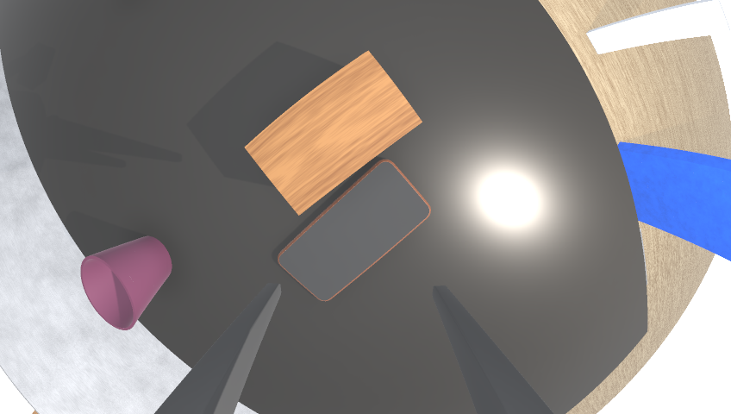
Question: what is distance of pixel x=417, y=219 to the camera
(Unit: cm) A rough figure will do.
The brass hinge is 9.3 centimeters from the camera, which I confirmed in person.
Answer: 25 centimeters

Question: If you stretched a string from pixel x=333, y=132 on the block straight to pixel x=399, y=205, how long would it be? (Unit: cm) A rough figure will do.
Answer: 11 centimeters

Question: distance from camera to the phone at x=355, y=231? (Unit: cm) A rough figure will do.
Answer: 25 centimeters

